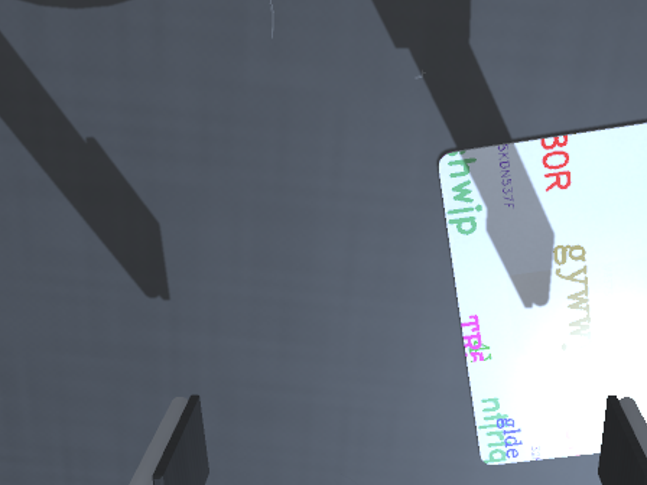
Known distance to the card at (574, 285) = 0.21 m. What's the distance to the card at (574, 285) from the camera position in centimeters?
21 cm.

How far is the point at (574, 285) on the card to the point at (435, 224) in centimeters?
4.9 cm.

